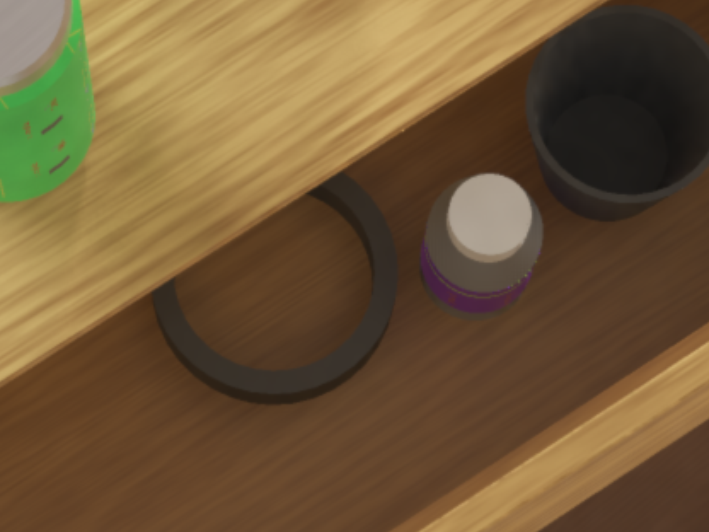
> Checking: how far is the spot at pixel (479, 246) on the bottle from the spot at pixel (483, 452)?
approximately 0.11 metres
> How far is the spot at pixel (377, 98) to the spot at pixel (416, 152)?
approximately 0.15 metres
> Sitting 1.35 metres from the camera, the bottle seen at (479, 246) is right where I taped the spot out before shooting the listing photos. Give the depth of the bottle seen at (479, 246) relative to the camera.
1.35 metres
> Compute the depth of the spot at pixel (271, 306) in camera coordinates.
approximately 1.43 metres
